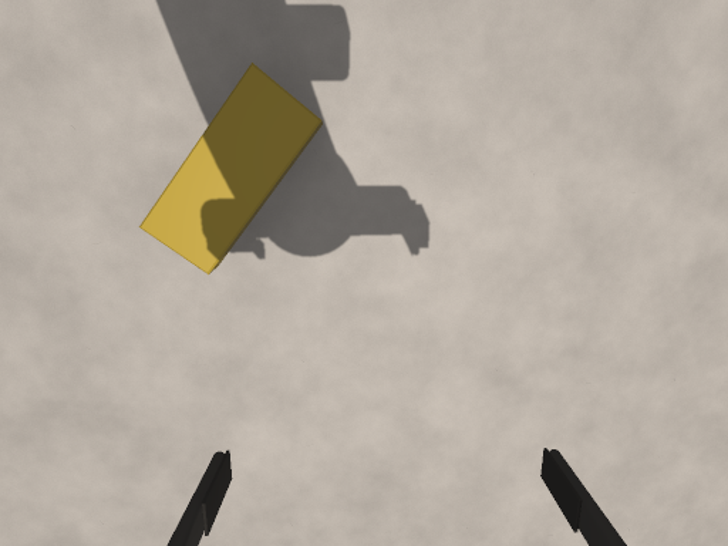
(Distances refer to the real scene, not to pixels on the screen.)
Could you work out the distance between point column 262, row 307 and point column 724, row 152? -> Approximately 37.7 centimeters.
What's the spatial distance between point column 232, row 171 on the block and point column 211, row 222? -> Just about 3.7 centimeters.
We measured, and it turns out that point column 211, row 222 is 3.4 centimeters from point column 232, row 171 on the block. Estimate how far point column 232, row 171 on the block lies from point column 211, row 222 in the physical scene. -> According to the information above, 3.4 centimeters.
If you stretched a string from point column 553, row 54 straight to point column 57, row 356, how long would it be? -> Straight line: 39.7 centimeters.
